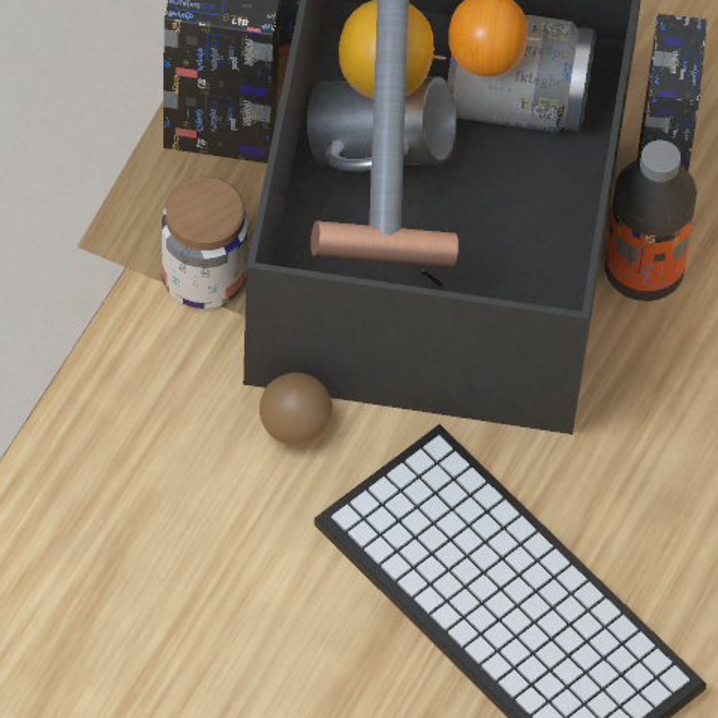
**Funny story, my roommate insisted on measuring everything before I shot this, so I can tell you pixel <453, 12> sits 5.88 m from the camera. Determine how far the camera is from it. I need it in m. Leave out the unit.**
5.88

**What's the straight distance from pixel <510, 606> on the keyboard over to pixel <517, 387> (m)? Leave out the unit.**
0.24

